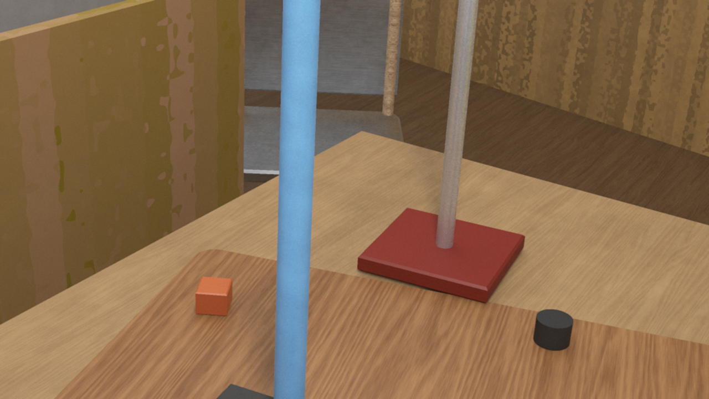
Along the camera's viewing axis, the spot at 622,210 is 101.1 centimeters out.
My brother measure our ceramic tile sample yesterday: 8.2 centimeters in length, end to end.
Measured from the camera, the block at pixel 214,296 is 78.3 centimeters away.
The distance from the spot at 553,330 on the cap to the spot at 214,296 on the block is 25.6 centimeters.
